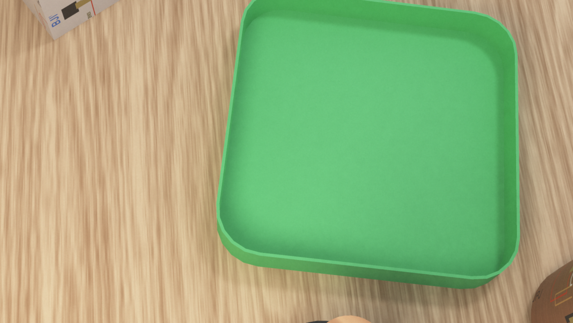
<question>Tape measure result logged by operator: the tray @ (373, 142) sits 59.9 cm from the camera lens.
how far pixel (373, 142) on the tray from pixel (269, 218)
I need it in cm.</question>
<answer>9.7 cm</answer>
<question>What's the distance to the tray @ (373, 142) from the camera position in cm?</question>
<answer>59.9 cm</answer>
